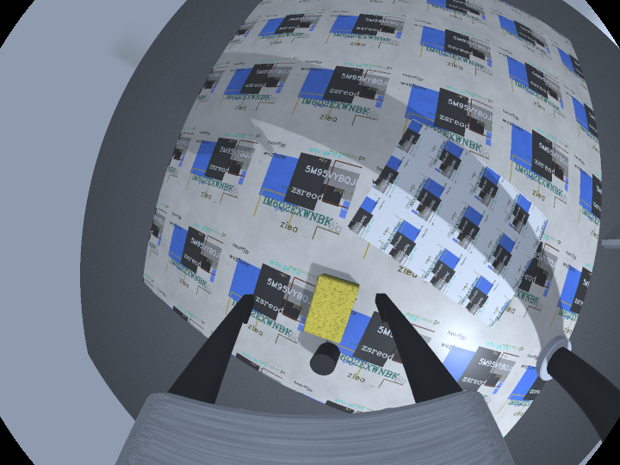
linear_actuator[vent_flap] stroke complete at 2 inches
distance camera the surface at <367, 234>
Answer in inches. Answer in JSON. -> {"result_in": 12.7}
